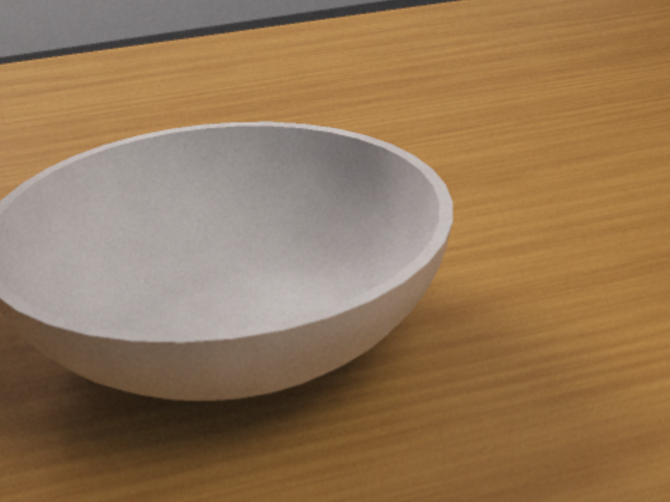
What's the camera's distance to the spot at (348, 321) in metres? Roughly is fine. 0.2 metres.
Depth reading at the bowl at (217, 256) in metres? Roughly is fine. 0.28 metres.
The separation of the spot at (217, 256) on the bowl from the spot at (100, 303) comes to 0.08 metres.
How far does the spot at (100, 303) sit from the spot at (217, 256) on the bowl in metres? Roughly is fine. 0.08 metres.
